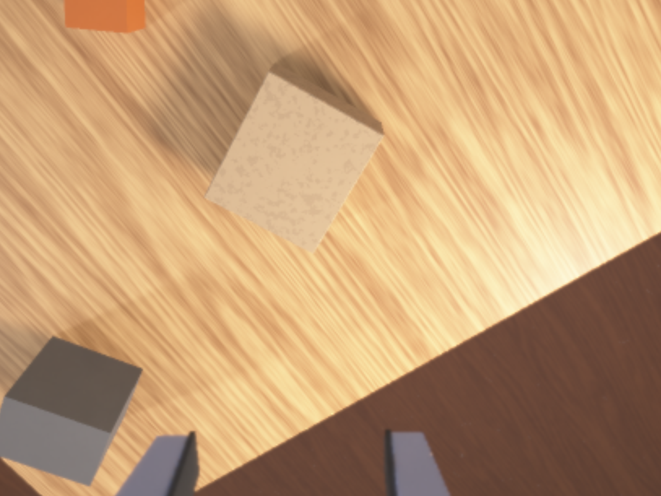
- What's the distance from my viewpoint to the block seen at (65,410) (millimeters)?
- 430 mm
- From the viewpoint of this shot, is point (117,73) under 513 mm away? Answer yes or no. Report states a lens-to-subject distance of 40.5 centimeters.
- Yes
